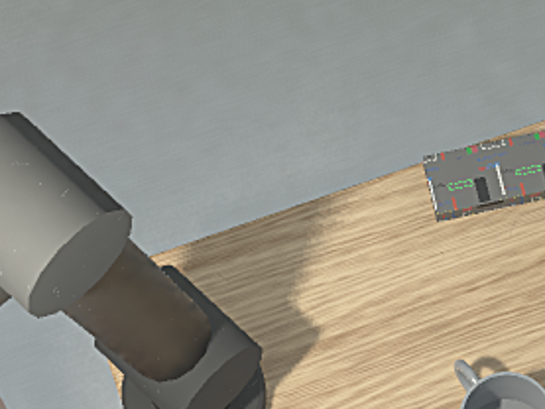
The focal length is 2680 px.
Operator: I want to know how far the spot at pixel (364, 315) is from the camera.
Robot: 2.56 m.
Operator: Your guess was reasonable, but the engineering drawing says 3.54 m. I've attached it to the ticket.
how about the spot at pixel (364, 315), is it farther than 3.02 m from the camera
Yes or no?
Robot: Yes.
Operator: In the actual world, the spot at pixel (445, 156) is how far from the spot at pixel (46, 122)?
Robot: 1.58 m.
